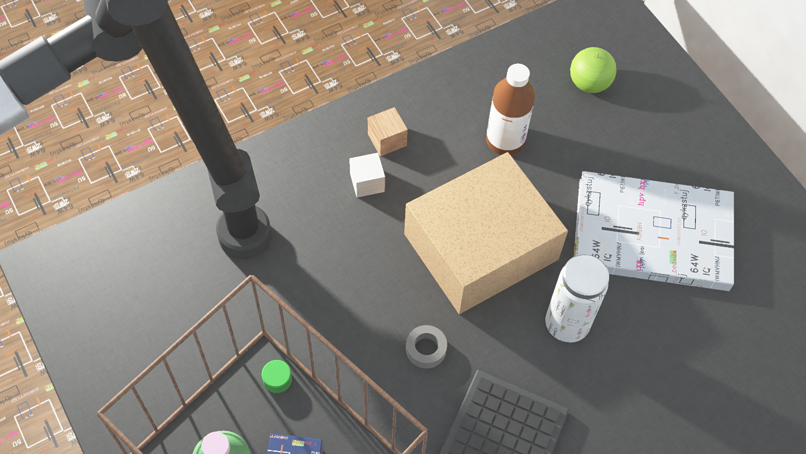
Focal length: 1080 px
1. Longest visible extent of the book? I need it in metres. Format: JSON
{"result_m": 0.22}
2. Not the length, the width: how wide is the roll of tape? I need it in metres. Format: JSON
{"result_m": 0.05}
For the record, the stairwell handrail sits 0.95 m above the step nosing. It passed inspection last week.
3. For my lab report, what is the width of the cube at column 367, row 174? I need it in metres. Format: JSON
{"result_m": 0.05}
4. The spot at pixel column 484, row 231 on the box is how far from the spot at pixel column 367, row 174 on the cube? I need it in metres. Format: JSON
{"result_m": 0.2}
